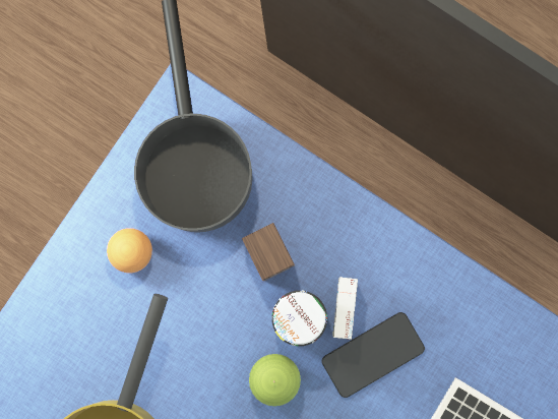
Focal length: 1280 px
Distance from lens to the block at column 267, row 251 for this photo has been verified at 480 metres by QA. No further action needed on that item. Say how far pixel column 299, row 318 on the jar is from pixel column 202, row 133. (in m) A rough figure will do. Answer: about 0.3 metres
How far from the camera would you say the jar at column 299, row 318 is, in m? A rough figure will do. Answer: about 1.8 metres
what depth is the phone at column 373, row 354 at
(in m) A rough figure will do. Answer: about 1.9 metres
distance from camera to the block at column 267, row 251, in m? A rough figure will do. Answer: Roughly 1.9 metres. The 480 metres figure must have the wrong number or unit.
